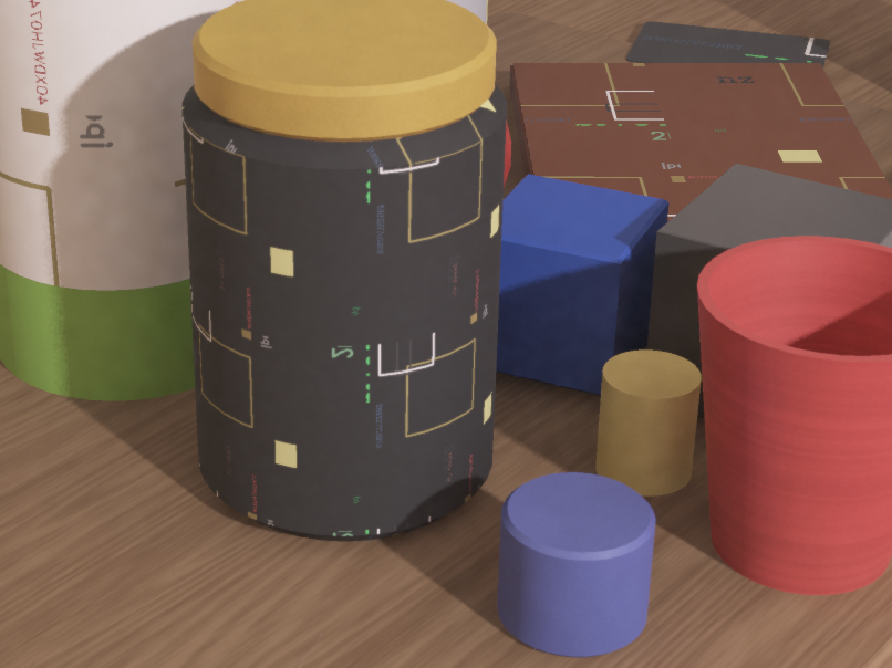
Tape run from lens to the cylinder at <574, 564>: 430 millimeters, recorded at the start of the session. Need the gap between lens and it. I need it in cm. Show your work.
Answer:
Depth ≈ 43.0 cm (given)
So the depth is 43.0 cm.
